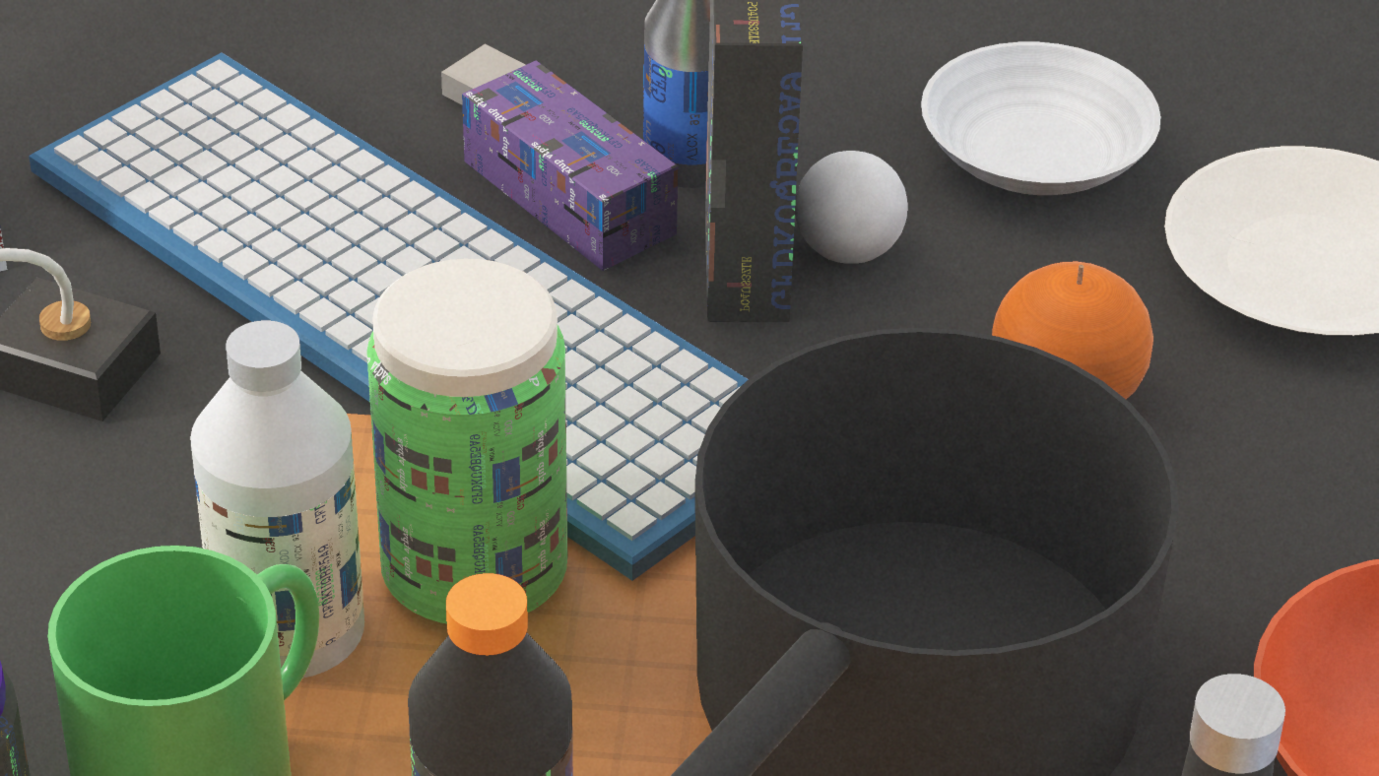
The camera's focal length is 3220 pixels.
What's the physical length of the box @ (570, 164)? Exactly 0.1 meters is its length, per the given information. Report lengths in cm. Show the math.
True size = 10.0 cm (from the question)
So the length is 10.0 cm.
